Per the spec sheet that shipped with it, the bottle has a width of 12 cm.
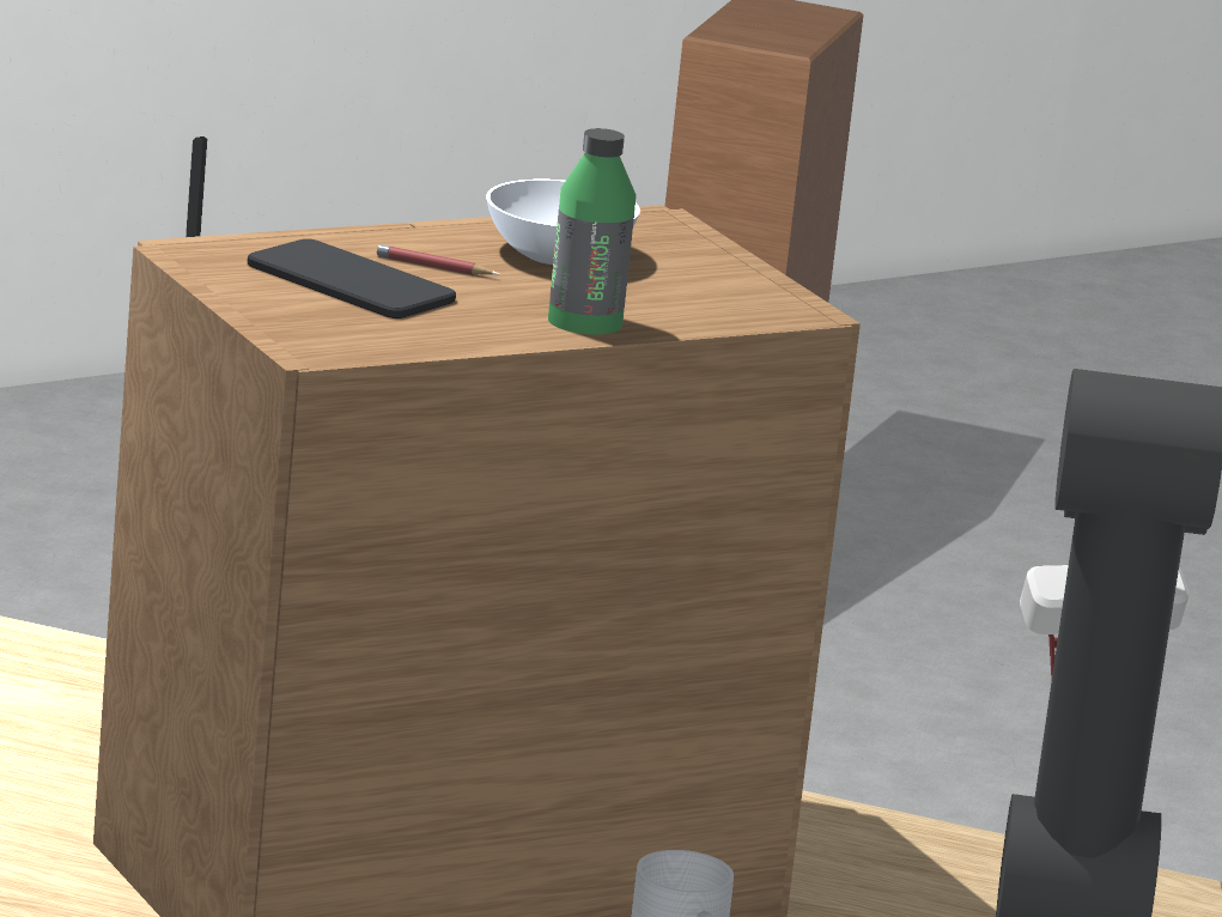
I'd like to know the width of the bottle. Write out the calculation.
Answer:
Real size ≈ 12.0 cm (from the question)
So the width is 12.0 cm.
